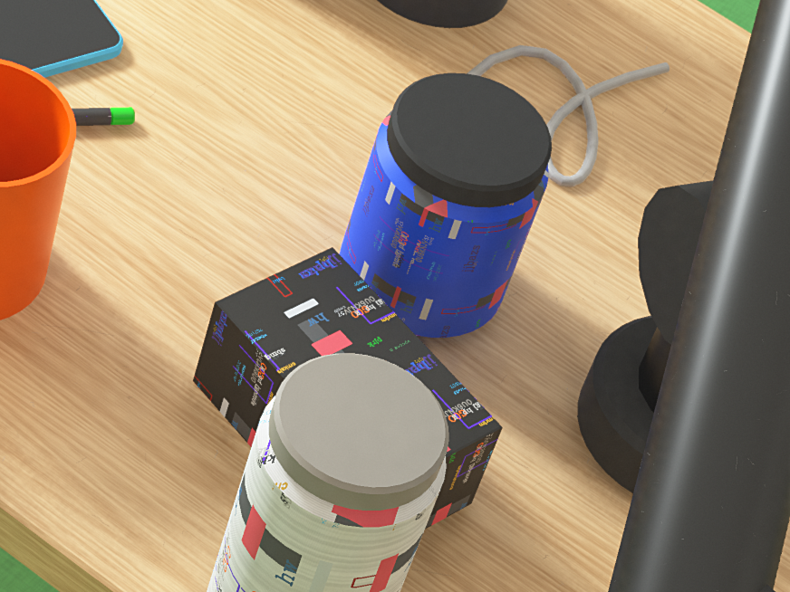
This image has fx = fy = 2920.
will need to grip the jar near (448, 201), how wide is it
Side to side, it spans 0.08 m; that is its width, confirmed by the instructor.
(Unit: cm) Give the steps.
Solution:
True size = 8.0 cm (given)
No estimate is needed, so the answer is 8.0 cm.
